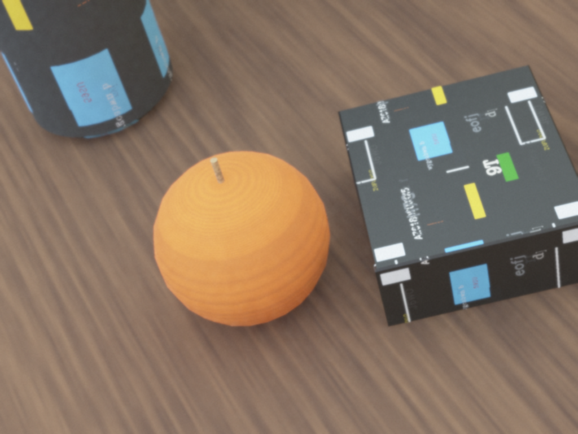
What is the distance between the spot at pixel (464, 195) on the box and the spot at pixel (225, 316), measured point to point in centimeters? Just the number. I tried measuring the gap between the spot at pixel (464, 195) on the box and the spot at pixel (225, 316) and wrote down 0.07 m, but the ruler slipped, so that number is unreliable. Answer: 9.4
